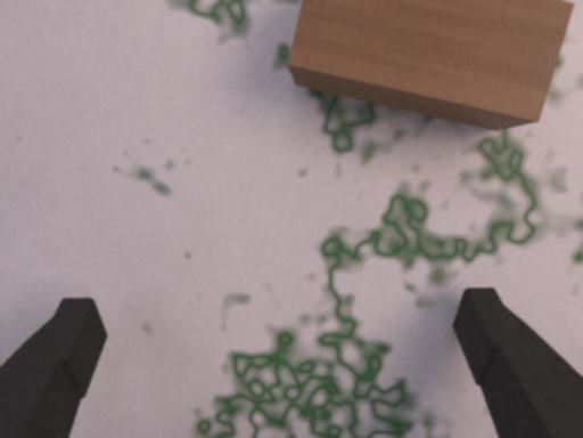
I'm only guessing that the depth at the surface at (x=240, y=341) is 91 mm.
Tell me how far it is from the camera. Approx. 147 mm
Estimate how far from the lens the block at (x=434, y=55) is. Approx. 106 mm
